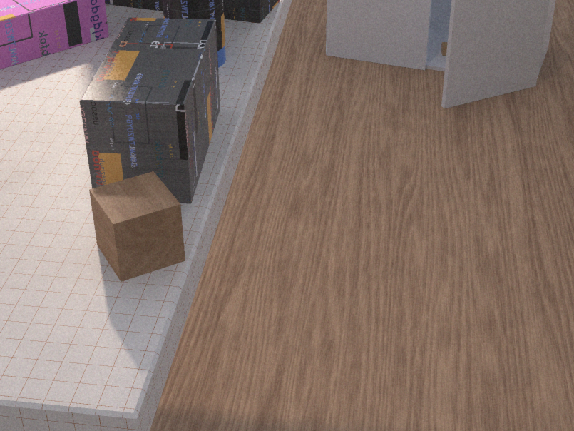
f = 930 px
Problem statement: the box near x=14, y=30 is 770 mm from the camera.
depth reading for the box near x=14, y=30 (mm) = 770
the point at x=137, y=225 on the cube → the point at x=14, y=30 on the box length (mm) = 323
